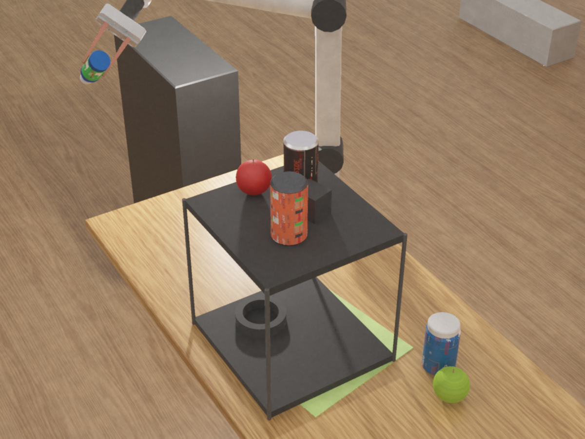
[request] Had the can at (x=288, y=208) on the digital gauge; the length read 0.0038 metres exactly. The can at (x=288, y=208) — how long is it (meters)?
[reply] That 0.0038 metres doesn't fit this picture. I'd estimate 0.13 metres.
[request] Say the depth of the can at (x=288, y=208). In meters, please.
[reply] Roughly 1.66 metres.
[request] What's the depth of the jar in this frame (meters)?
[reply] Maybe 1.84 metres.
